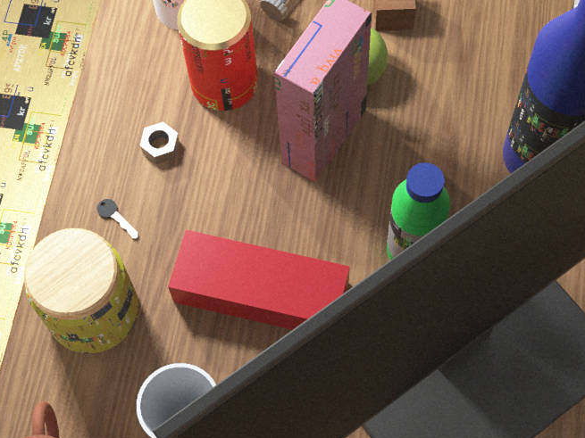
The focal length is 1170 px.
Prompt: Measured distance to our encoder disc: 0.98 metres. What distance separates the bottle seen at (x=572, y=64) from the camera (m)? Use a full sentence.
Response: The depth of the bottle seen at (x=572, y=64) is 0.907 m.

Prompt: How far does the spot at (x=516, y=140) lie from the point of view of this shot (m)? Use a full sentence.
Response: The camera depth at the spot at (x=516, y=140) is 1.049 m.

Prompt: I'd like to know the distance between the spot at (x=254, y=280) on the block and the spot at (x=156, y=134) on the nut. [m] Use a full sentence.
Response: Measured point to point, the spot at (x=254, y=280) on the block and the spot at (x=156, y=134) on the nut are 0.192 m apart.

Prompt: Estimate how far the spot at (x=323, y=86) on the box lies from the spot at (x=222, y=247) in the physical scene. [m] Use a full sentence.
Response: As the crow flies, the spot at (x=323, y=86) on the box to the spot at (x=222, y=247) is 0.178 m.

